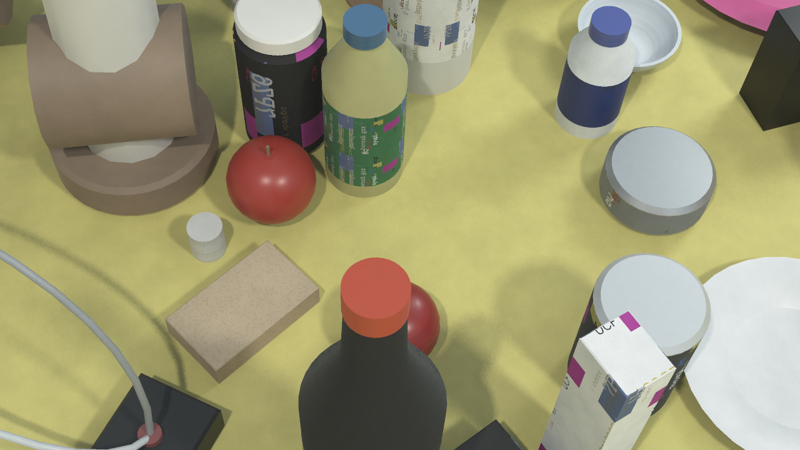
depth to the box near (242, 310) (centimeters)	77.1
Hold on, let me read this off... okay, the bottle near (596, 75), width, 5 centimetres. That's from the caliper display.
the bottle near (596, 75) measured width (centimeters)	5
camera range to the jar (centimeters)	77.4
